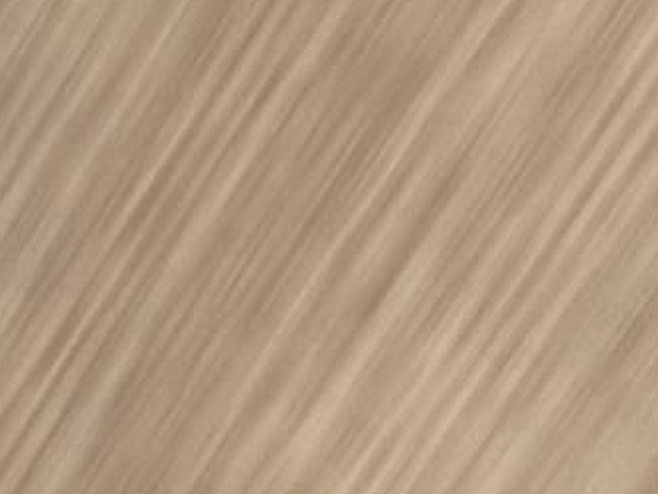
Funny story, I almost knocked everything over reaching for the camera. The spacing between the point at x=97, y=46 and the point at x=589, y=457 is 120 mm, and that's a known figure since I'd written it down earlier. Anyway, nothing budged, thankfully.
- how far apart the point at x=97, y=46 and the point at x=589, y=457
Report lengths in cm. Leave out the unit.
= 12
